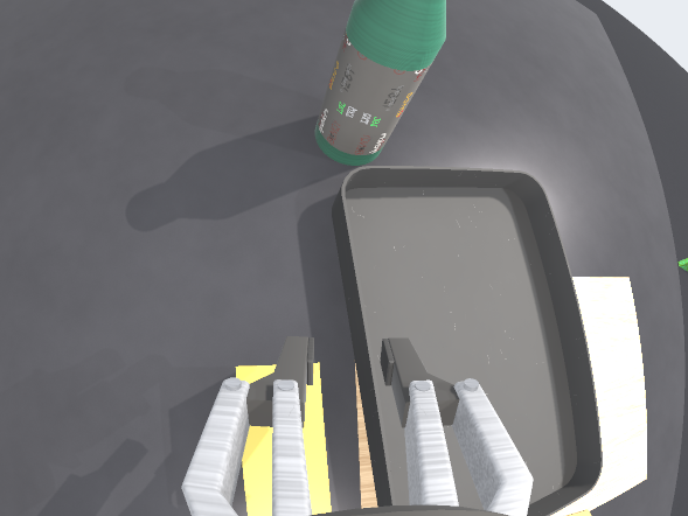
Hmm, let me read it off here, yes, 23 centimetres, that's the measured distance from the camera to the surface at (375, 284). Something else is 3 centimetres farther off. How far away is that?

26 centimetres

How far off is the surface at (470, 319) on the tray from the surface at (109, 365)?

22 centimetres

